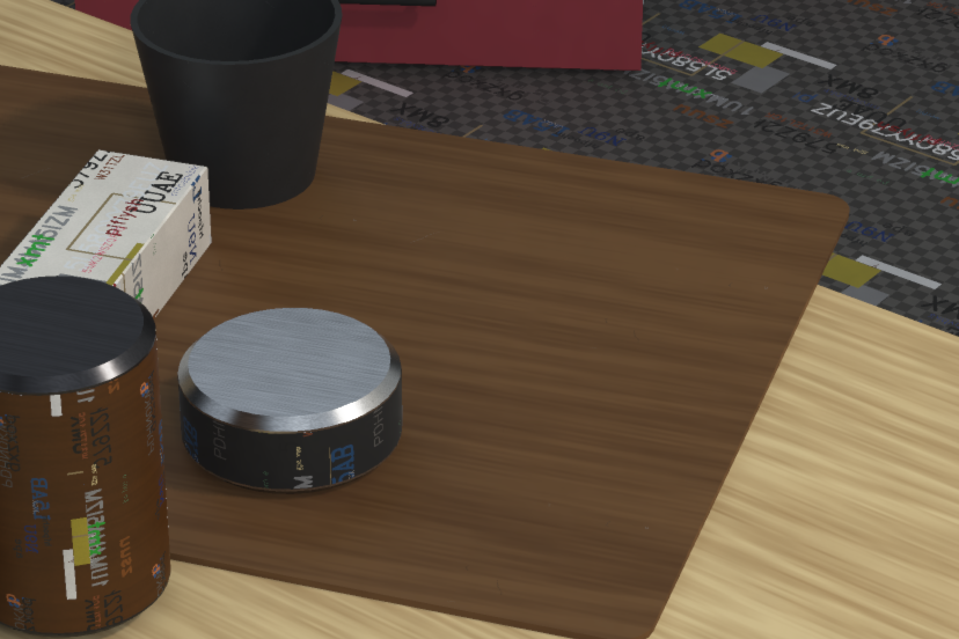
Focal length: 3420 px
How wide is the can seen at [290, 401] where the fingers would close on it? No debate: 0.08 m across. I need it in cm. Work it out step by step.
Physical size ≈ 8.0 cm (from the question)
Answer: 8.0 cm
